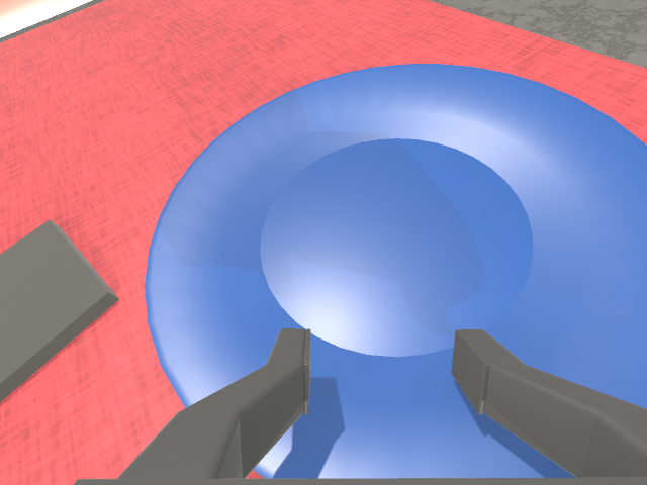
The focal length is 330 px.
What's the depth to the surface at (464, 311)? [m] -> Approximately 0.135 m
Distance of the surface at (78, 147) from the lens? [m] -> Approximately 0.265 m
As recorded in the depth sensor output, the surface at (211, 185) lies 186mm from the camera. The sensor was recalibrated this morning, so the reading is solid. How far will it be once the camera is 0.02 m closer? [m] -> 0.166 m
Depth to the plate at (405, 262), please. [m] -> Approximately 0.153 m
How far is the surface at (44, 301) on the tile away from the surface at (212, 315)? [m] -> Approximately 0.099 m
